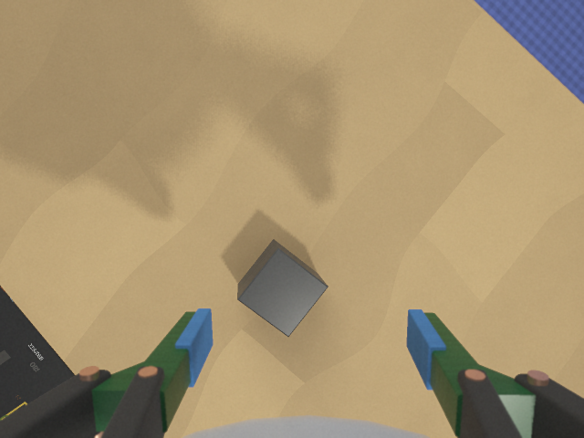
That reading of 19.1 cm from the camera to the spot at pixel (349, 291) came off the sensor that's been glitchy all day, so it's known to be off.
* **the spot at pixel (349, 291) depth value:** 23.3 cm.
